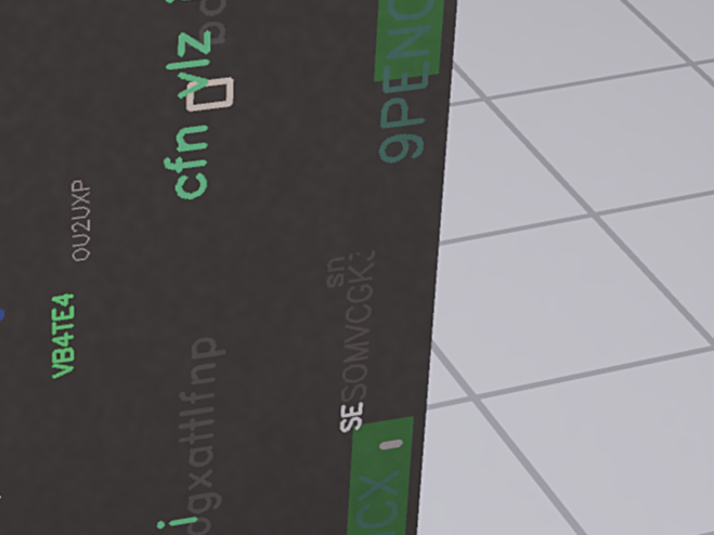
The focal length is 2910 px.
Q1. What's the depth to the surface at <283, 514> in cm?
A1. 48.9 cm

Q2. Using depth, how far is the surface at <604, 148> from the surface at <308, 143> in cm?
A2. 27.2 cm

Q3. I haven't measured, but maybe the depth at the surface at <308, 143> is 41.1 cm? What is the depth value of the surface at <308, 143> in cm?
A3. 45.1 cm

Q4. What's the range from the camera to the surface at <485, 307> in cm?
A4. 65.1 cm

